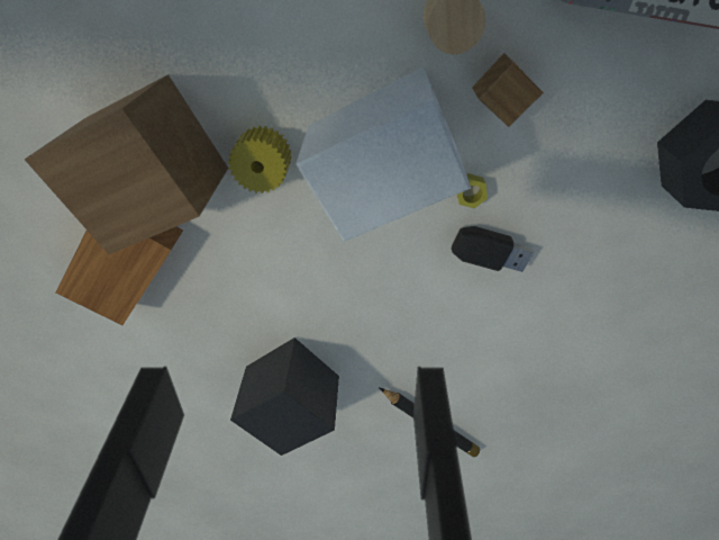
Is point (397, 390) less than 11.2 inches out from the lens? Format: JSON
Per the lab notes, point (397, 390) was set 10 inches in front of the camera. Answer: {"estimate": true}
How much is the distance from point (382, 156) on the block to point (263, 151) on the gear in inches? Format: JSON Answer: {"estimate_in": 1.8}
